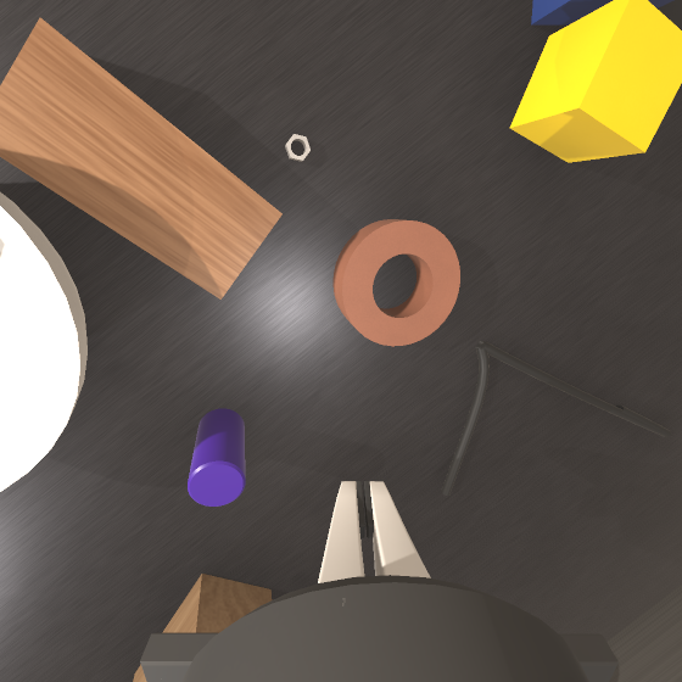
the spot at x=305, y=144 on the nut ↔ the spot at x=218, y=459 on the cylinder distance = 0.14 m
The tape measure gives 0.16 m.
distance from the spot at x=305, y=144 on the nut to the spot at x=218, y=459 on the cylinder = 0.16 m
